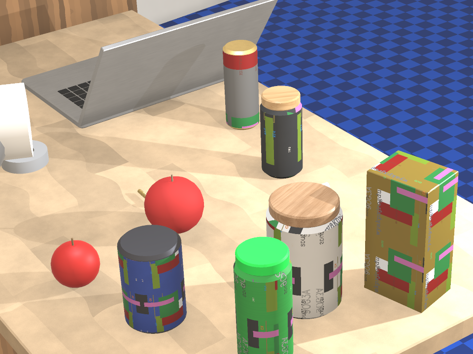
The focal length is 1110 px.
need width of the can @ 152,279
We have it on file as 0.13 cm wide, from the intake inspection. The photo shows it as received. It looks closer to 7 cm, so I'd double-check that 0.13 cm.
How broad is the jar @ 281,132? 6 cm.
